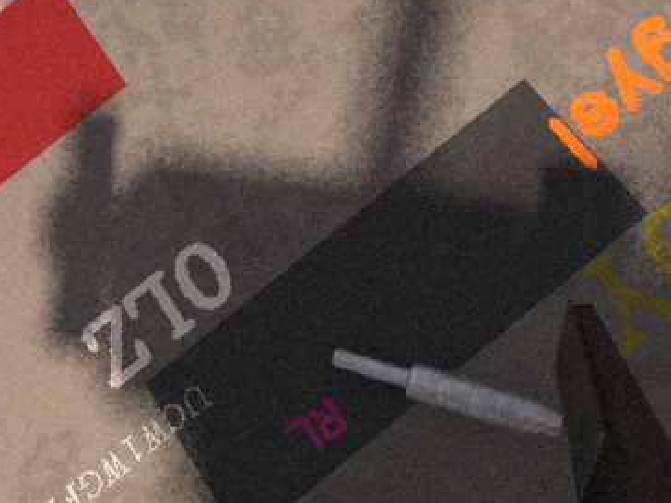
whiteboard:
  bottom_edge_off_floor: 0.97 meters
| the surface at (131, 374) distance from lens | 0.174 meters |
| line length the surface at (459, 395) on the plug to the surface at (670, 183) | 0.066 meters |
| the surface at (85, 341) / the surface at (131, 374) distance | 0.015 meters |
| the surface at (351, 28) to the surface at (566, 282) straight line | 0.083 meters |
